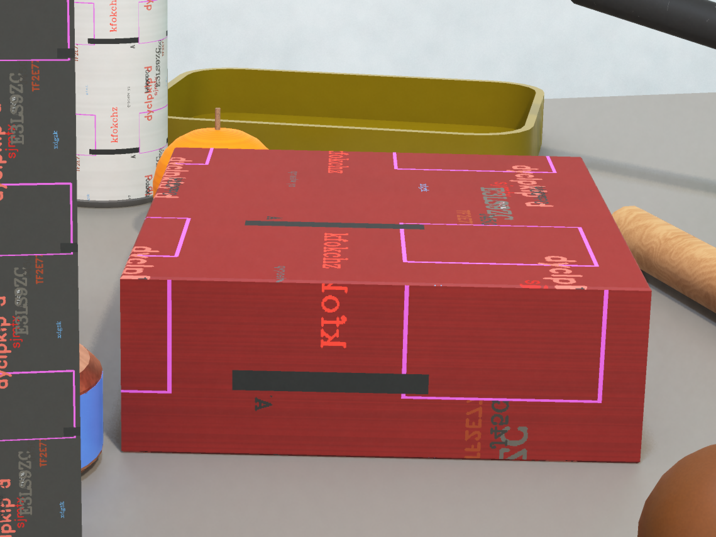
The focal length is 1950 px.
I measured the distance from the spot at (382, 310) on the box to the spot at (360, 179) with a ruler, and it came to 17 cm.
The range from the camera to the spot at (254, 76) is 137.1 cm.
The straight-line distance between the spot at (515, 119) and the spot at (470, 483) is 65.1 cm.
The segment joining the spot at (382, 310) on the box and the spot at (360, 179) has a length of 17 cm.
